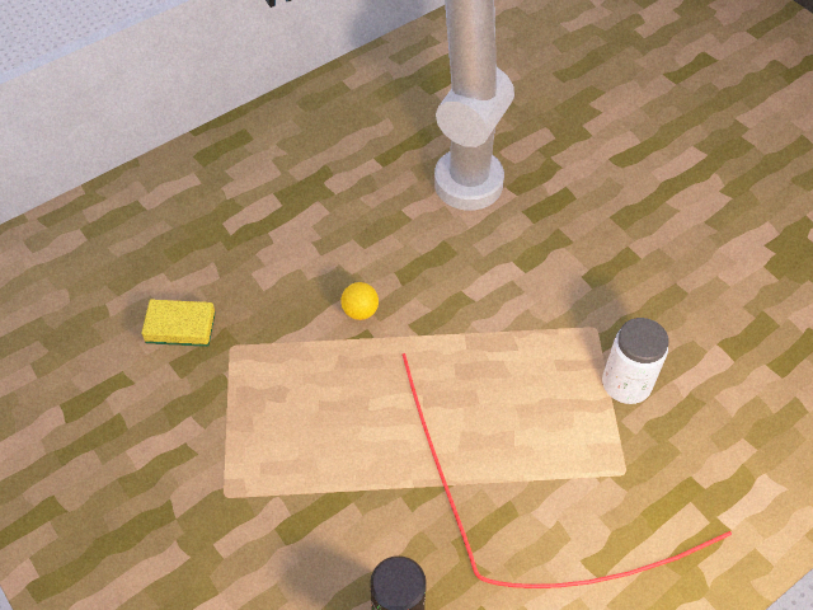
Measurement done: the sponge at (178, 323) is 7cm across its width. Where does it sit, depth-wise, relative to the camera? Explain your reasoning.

Real size = 7.0 cm (given)
Opposite edges: (177, 345), (180, 302)
Size in the image = √((180 − 177)² + (345 − 302)²) = 43 px
Focal length ≈ 1000 px
Distance = focal length × real size / size in the image = 1000 × 7.0 / 43 = 162.8 cm
